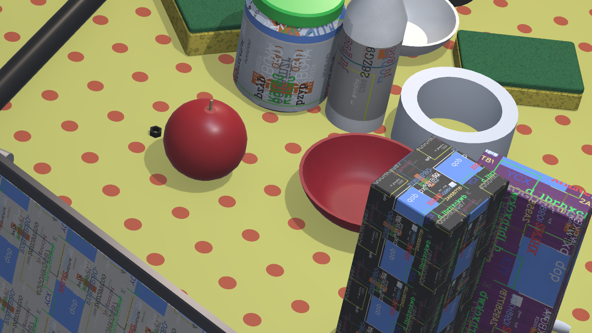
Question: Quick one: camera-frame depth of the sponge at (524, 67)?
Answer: 1.8 m

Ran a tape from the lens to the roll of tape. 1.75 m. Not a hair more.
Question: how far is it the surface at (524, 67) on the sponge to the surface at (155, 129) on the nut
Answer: 0.35 m

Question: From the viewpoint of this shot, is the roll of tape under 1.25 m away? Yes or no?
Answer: no

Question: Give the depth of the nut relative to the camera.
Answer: 1.68 m

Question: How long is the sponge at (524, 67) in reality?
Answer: 0.12 m

